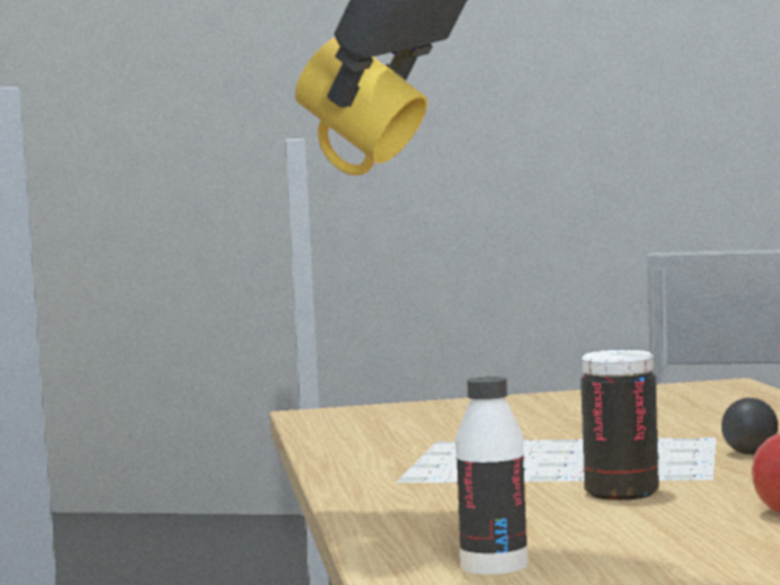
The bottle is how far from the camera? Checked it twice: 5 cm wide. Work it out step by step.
Real size ≈ 5.0 cm (your figure)
Edge pixels: (457, 476), (524, 474)
Size in the image = sqrt((524 - 457)^2 + (476 - 474)^2) = 67 px
Focal length ≈ 1610 px
Depth = focal length * real size / size in the image = 1610 * 5.0 / 67 = 120.1 cm
